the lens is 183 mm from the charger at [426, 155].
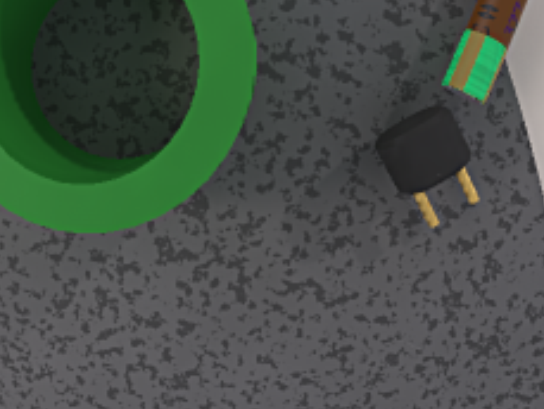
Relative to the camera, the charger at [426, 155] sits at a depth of 183 mm.
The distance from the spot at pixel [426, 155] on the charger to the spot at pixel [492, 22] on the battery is 58 mm.
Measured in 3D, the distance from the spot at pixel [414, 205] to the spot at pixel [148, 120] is 113 mm.
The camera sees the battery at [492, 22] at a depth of 178 mm.
